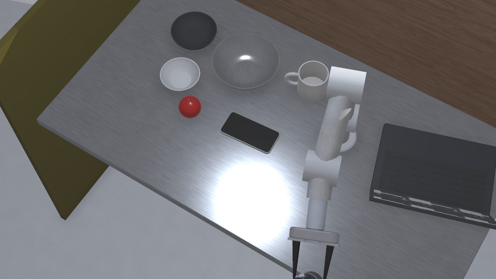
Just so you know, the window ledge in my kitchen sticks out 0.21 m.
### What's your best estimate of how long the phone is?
0.15 m

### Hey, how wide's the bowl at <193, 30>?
0.13 m

